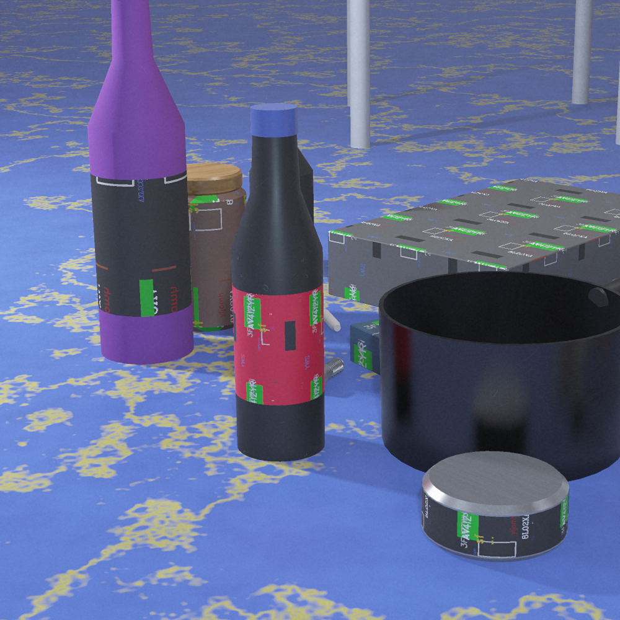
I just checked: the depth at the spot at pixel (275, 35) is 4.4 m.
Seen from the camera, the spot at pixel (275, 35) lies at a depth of 4.4 m.
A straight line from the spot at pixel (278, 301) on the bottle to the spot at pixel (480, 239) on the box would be 0.5 m long.
